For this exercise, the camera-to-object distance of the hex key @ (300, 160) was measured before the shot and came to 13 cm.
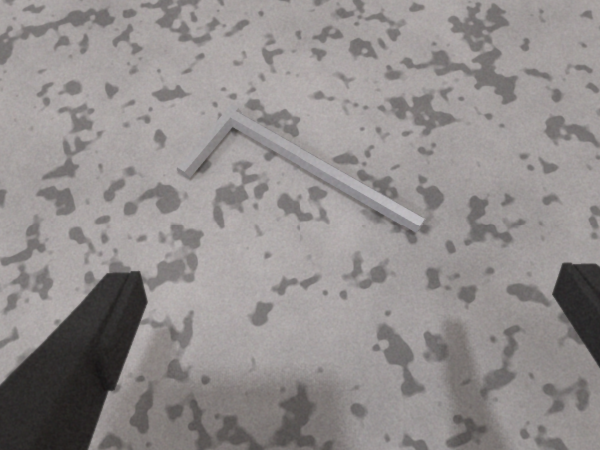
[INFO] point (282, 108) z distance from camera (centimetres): 14.1
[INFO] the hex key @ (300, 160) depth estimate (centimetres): 13
